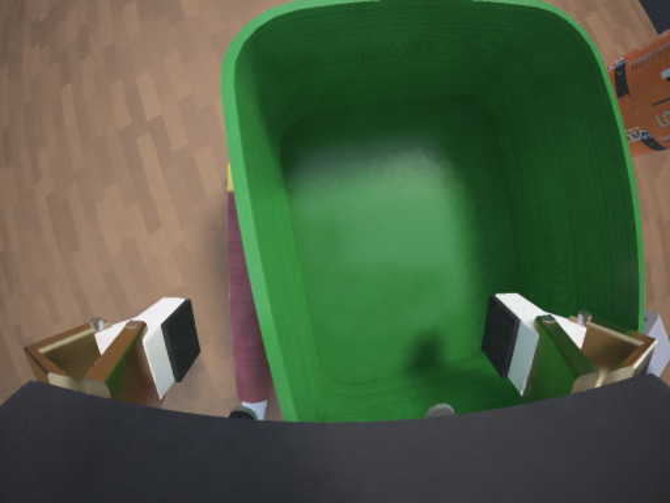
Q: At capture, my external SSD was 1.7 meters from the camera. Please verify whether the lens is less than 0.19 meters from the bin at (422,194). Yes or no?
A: yes
